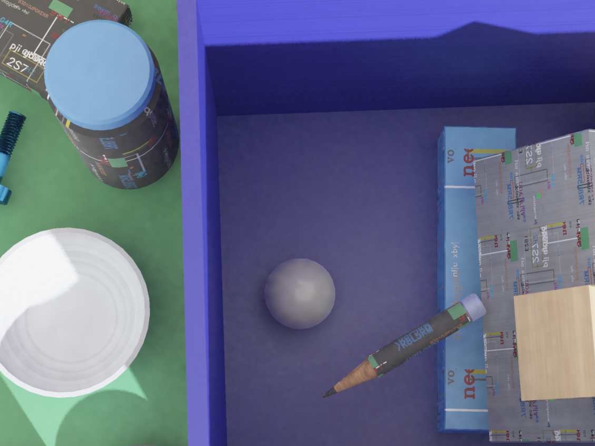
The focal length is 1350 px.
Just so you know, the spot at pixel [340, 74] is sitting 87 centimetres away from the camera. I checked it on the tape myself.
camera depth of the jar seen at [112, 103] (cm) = 78
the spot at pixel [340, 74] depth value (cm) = 87
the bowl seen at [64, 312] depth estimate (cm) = 93
